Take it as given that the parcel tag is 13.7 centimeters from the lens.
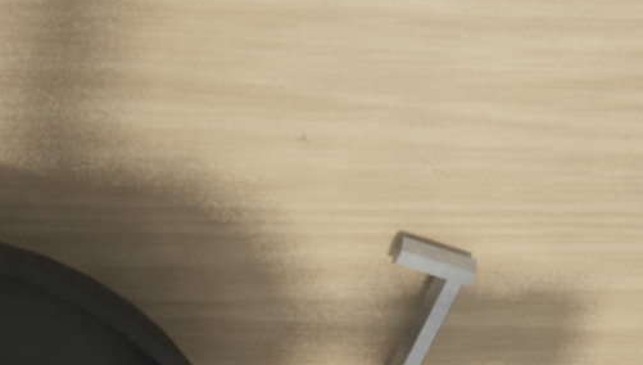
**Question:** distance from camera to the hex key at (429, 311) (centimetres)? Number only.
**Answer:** 13.7

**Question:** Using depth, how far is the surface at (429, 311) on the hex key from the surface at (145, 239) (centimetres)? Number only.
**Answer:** 6

